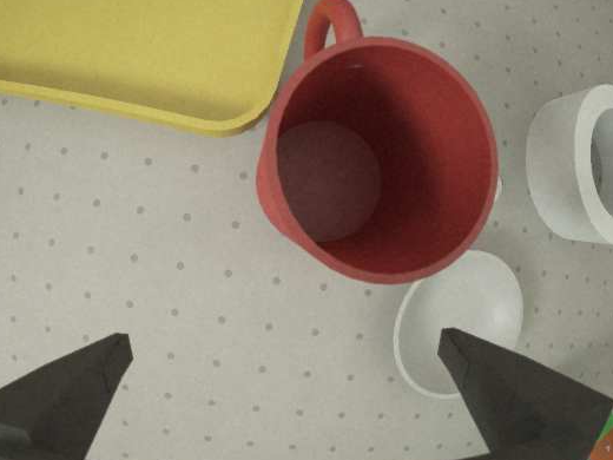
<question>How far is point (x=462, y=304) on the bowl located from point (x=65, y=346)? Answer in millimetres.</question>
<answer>250 mm</answer>
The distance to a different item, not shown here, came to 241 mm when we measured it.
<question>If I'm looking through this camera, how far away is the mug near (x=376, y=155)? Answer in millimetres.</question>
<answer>211 mm</answer>
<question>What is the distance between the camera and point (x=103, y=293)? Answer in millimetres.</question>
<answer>199 mm</answer>
